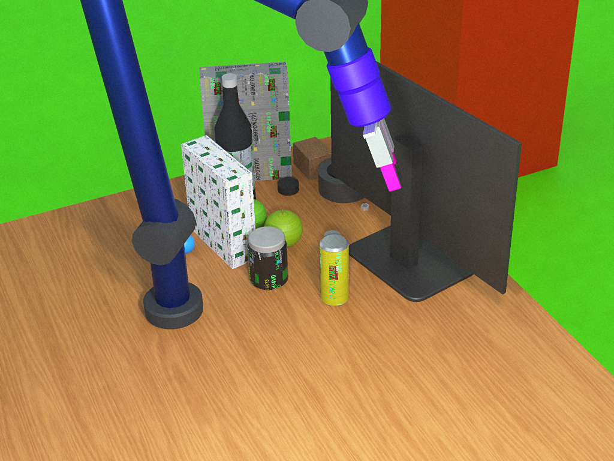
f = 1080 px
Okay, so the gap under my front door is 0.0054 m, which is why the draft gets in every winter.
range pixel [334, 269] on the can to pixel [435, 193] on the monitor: 0.2 m.
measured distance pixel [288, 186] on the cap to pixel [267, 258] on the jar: 0.3 m.
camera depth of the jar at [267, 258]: 2 m.
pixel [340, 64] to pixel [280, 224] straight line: 0.6 m.
